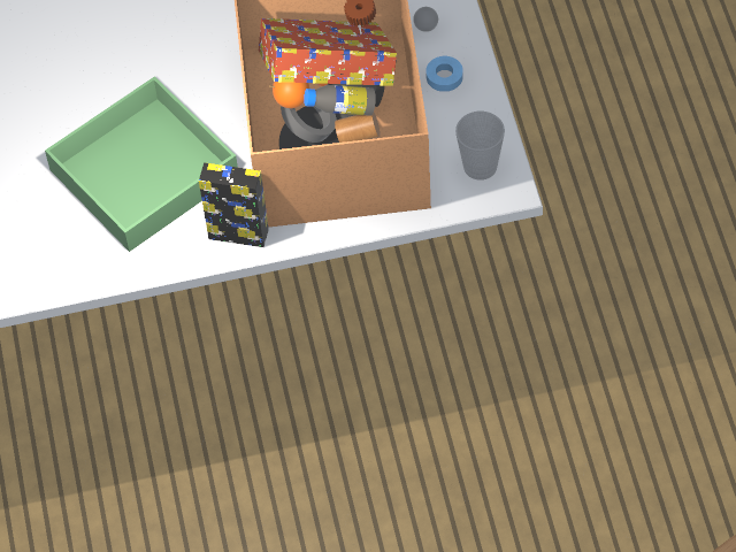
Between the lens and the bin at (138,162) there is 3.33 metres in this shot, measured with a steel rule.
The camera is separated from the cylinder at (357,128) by 3.24 metres.
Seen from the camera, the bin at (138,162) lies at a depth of 3.33 metres.
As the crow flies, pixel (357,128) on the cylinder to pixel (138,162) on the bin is 0.31 metres.
